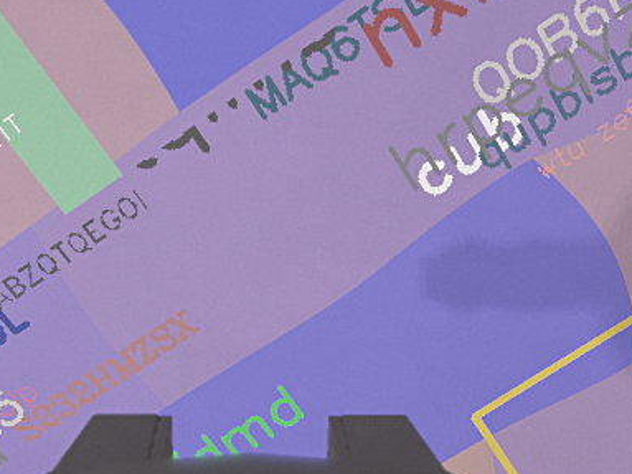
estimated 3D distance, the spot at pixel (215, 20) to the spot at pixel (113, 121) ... 3.1 centimeters
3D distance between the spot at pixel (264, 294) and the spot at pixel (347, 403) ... 3.6 centimeters
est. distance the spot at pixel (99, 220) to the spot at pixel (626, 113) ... 12.4 centimeters
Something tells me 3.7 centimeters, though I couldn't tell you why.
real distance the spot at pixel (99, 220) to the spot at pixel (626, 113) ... 12.4 centimeters
